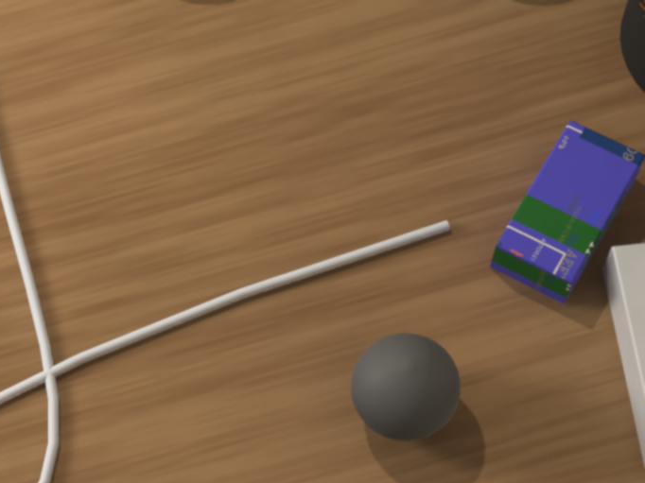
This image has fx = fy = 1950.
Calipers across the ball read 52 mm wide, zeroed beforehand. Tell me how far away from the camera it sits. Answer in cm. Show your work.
Physical size = 5.2 cm (as stated)
Opposite edges: (351, 387), (460, 387)
Size in the image = 460 - 351 = 109 px
Depth = focal length * physical size / size in the image = 1950 * 5.2 / 109 = 93.0 cm
